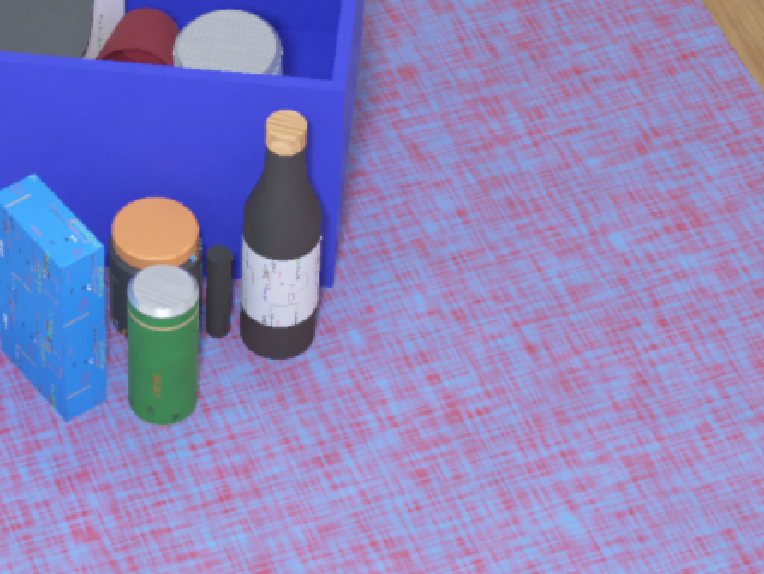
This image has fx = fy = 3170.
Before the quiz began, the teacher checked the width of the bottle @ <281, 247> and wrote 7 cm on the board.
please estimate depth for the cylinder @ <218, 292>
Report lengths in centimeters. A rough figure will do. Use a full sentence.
Seen from the camera, the cylinder @ <218, 292> lies at a depth of 303 cm.

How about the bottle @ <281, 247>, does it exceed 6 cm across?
Yes.

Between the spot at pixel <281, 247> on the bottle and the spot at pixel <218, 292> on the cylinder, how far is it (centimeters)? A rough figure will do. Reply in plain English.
Straight-line distance, the spot at pixel <218, 292> on the cylinder to the spot at pixel <281, 247> on the bottle: 11 cm.

